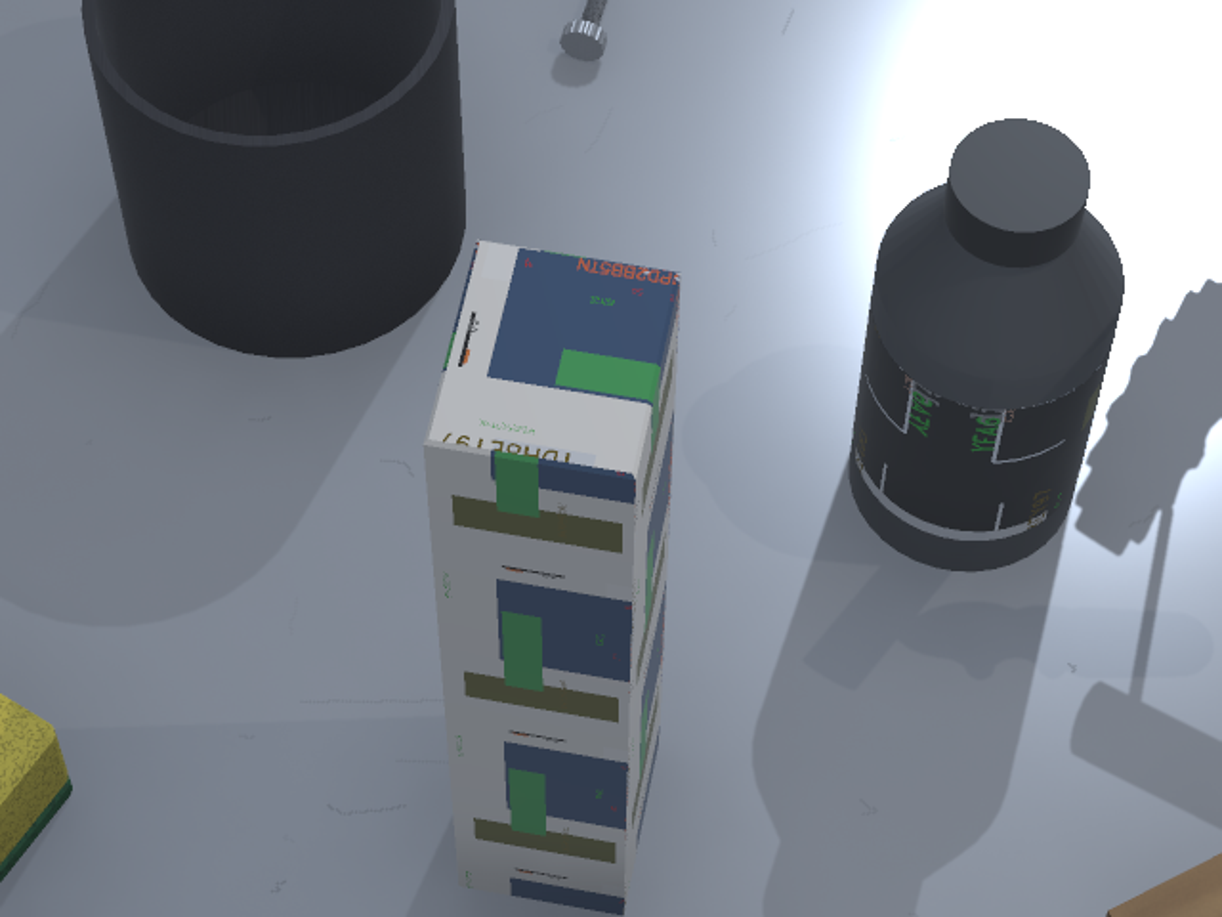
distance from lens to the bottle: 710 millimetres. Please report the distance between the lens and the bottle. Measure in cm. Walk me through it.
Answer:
Depth ≈ 71.0 cm (your figure)
No estimate is needed, so the answer is 71.0 cm.
